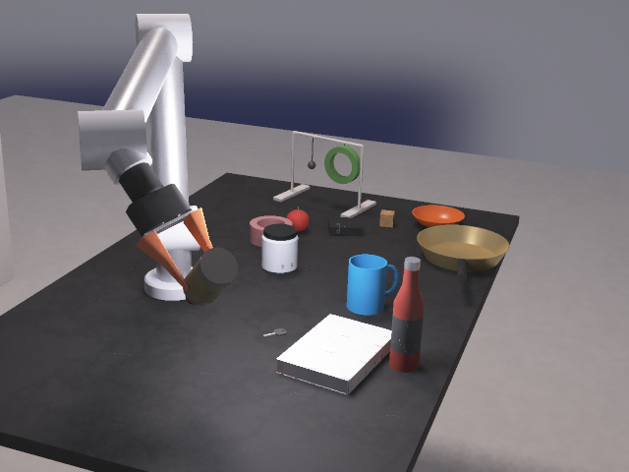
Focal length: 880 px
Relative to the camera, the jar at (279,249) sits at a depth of 7 ft.
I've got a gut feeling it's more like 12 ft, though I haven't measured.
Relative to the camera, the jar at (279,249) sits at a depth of 7 ft.
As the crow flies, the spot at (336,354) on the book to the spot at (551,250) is 11 ft.
